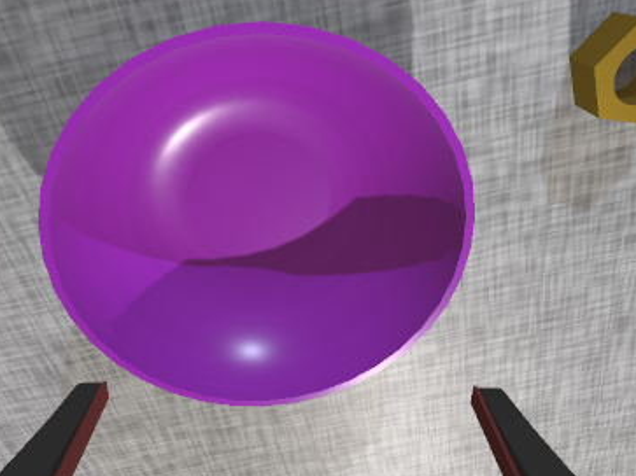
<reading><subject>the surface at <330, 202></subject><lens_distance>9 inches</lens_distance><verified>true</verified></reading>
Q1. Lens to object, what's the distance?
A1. 9 inches.

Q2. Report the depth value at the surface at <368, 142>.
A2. 8 inches.

